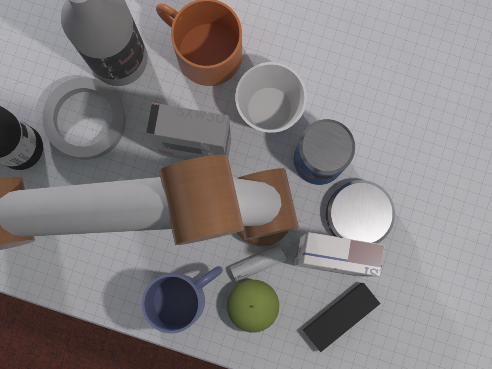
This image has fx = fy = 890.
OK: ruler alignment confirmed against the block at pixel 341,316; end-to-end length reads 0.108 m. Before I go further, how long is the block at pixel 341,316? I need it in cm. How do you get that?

True size = 10.8 cm (as stated)
So the length is 10.8 cm.
